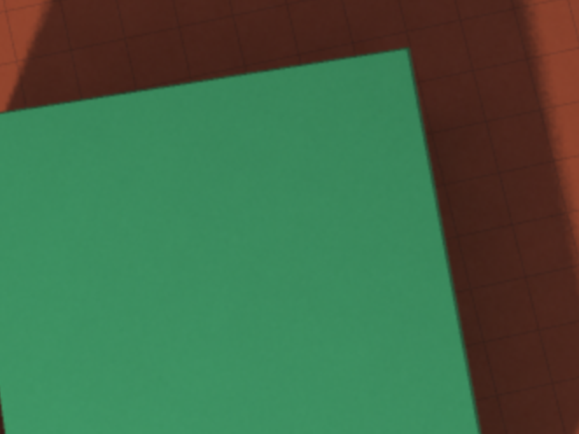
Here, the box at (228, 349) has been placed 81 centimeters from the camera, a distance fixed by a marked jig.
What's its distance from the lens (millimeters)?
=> 810
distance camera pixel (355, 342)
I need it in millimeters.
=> 810
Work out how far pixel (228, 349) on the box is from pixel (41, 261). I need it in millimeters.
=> 48
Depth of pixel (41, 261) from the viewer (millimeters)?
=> 817
